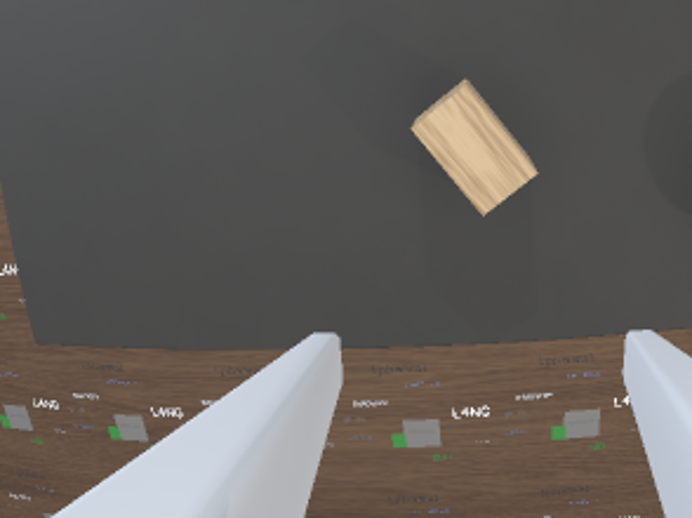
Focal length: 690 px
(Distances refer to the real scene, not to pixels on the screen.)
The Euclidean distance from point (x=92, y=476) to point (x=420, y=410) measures 0.896 m.
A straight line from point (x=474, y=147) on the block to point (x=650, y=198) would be 0.117 m long.
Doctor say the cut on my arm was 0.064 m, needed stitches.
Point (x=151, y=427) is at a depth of 1.599 m.
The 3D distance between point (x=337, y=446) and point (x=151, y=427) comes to 0.453 m.
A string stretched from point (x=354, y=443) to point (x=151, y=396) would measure 0.482 m.
